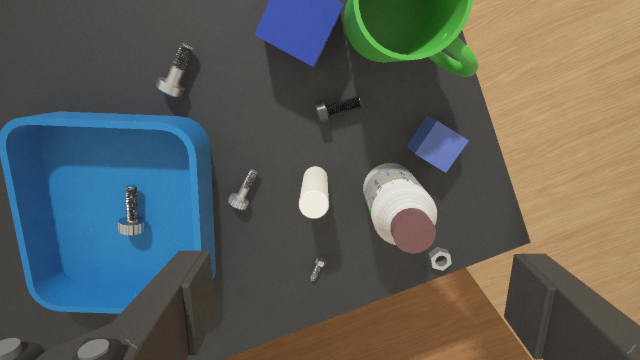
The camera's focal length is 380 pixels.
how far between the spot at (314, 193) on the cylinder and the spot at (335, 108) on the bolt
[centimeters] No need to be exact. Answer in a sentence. In the real scene, the spot at (314, 193) on the cylinder and the spot at (335, 108) on the bolt are separated by 9 cm, point to point.
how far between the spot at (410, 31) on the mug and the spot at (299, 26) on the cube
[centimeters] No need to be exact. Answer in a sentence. Measured point to point, the spot at (410, 31) on the mug and the spot at (299, 26) on the cube are 10 cm apart.
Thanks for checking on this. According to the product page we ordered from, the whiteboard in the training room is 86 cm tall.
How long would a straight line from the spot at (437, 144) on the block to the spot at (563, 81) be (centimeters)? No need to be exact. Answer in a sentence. The 3D distance between the spot at (437, 144) on the block and the spot at (563, 81) comes to 116 cm.
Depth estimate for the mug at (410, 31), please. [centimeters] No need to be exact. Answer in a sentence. The camera is separated from the mug at (410, 31) by 33 cm.
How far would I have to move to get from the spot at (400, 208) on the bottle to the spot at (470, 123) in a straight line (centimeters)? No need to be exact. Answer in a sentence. The direct distance between the spot at (400, 208) on the bottle and the spot at (470, 123) works out to 13 cm.
